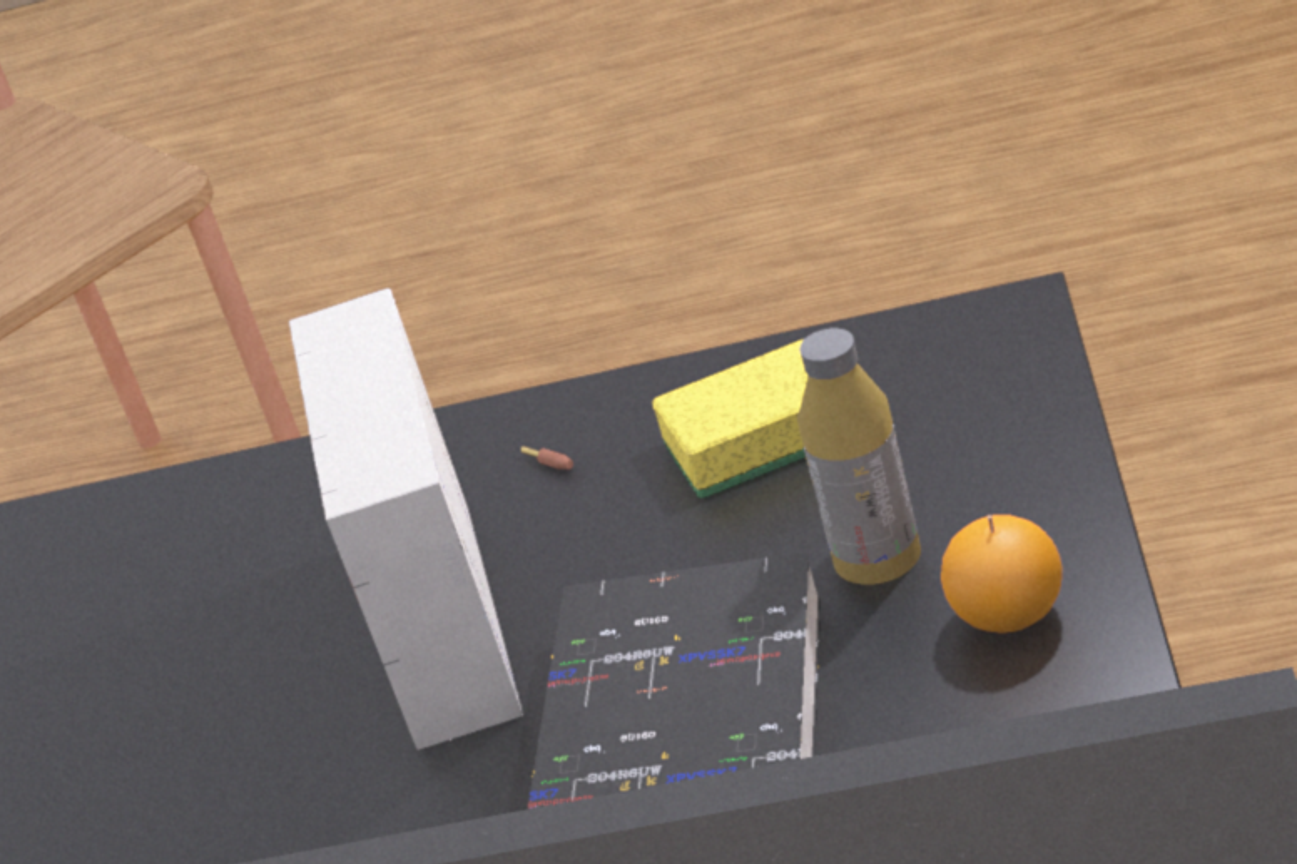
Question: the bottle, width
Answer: 0.05 m

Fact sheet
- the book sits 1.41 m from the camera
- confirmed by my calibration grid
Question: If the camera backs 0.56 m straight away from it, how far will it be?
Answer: 1.97 m

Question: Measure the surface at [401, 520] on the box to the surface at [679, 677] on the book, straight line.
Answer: 0.17 m

